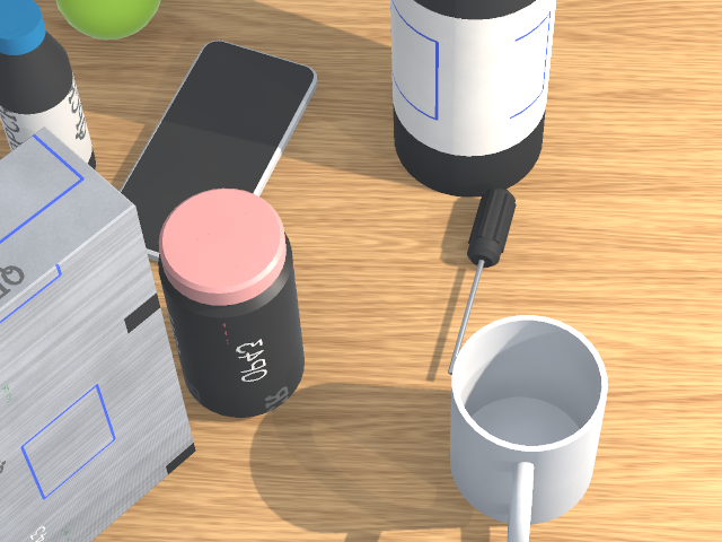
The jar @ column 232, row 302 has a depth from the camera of 82.9 cm.
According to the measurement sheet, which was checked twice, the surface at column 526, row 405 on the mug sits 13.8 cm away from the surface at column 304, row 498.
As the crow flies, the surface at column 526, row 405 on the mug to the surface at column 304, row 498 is 13.8 cm.
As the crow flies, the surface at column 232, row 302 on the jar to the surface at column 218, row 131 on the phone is 23.4 cm.
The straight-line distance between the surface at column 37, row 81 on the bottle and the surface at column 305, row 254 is 19.1 cm.
